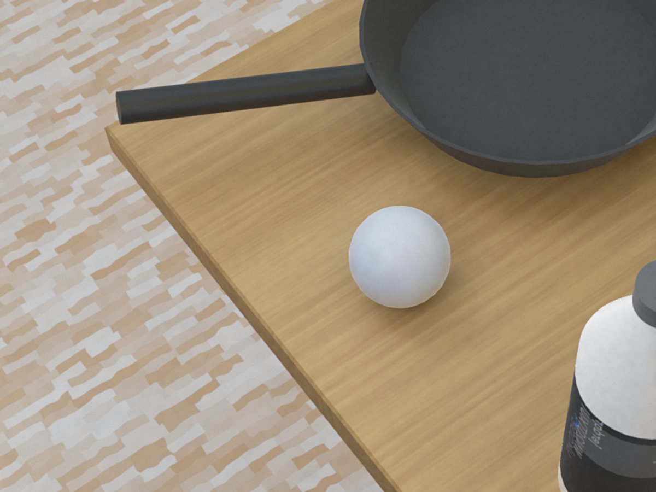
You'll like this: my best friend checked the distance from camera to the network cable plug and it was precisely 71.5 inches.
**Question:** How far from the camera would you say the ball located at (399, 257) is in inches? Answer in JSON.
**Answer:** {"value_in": 31.2}

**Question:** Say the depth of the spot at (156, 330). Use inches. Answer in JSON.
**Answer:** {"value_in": 68}

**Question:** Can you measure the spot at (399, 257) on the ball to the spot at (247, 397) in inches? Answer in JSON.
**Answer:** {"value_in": 35.5}

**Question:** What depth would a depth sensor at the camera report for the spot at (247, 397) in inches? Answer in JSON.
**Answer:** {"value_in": 65.4}

